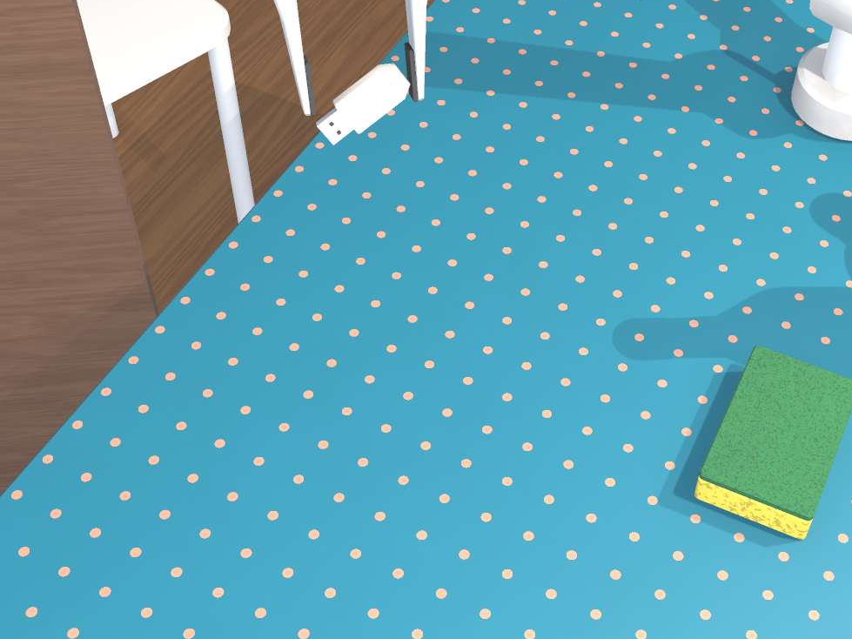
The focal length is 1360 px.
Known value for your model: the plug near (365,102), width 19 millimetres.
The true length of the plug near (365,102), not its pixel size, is 45 millimetres.
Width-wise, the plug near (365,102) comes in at 19 millimetres.
